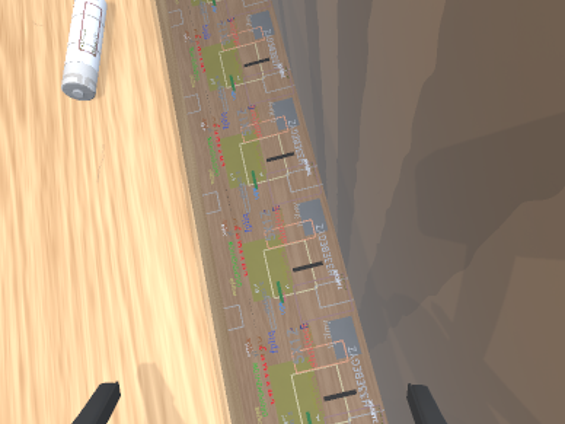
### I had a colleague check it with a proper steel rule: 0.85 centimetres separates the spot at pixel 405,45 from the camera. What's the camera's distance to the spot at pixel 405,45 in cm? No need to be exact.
0.85 centimetres can't be right. It looks like about 24 centimetres.

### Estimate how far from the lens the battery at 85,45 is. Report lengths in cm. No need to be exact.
Maybe 22 centimetres.

